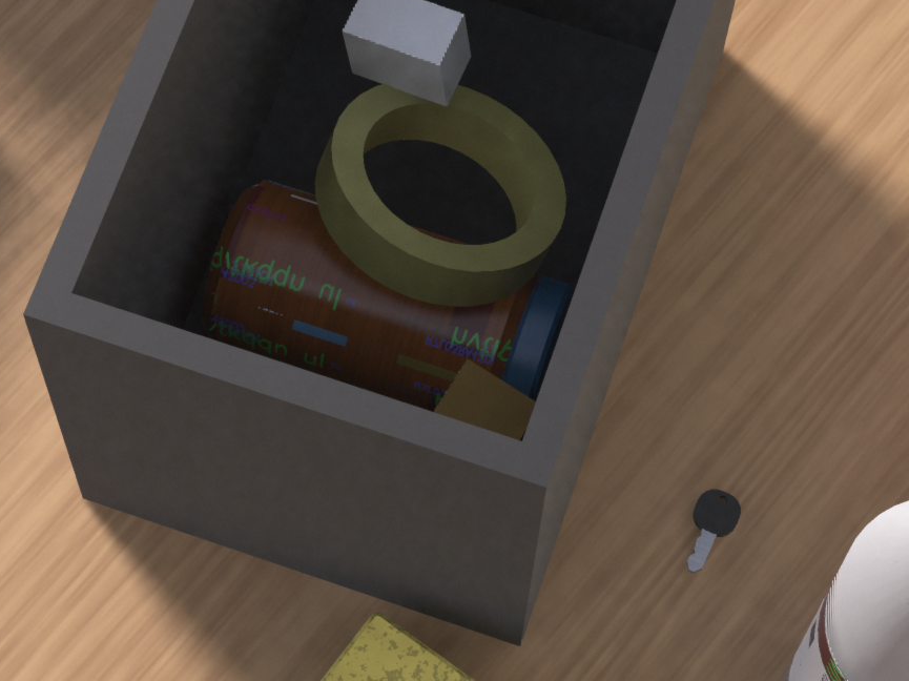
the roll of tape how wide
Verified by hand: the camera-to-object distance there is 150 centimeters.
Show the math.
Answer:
Distance ~ 150.0 cm (your figure)
Edges: (333, 132), (545, 252)
Size in pixels = sqrt((545 - 333)**2 + (252 - 132)**2) = 244 px
Focal length ~ 2880 px
Real size = distance * size in pixels / focal length = 150.0 * 244 / 2880 = 12.7 cm
